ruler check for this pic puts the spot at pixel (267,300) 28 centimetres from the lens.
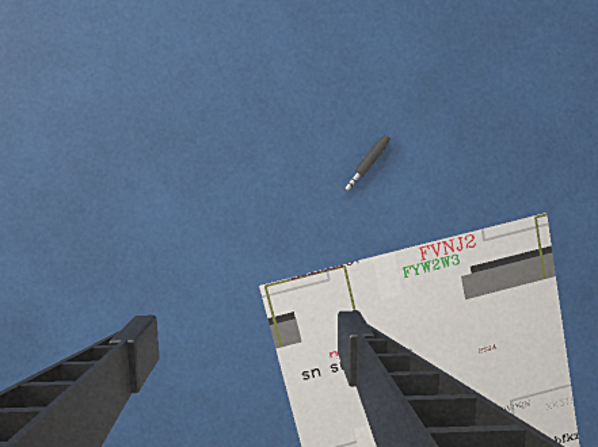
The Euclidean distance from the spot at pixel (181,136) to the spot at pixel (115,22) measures 7 centimetres.
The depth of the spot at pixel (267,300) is 28 centimetres.
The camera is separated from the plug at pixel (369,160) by 27 centimetres.
